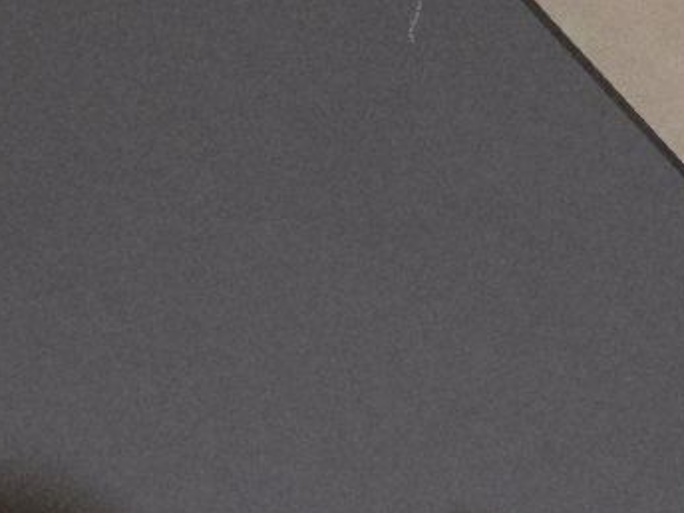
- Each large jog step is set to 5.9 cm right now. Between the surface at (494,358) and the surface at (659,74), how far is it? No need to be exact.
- approximately 64 cm
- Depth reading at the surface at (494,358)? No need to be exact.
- approximately 15 cm
